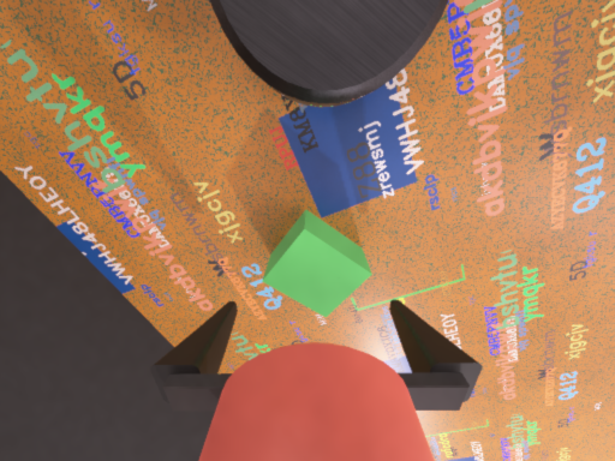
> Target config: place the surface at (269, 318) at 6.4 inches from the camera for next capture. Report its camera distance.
Maybe 7.3 inches.
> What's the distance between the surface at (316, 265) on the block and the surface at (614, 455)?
Somewhere around 18.1 inches.
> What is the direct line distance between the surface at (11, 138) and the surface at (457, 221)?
I get 10.5 inches.
